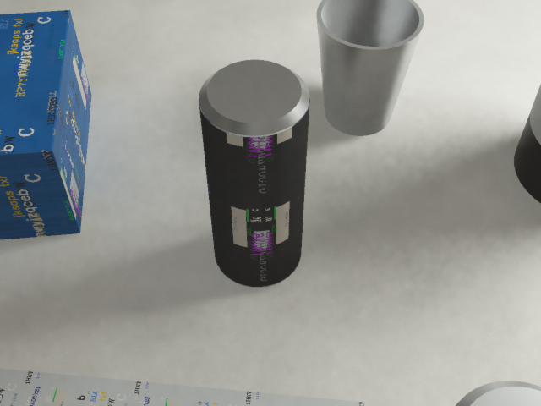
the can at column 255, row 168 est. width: 51 millimetres.
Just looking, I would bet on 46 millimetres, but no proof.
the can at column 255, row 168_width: 51 millimetres.
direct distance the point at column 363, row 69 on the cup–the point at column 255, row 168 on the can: 145 millimetres.
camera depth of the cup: 453 millimetres.
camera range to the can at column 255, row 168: 343 millimetres.
